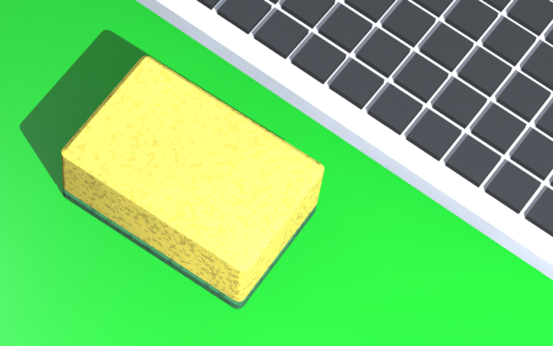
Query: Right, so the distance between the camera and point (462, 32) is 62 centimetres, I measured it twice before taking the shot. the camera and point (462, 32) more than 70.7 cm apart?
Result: No
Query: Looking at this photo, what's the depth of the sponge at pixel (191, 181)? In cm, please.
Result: Approx. 56.3 cm
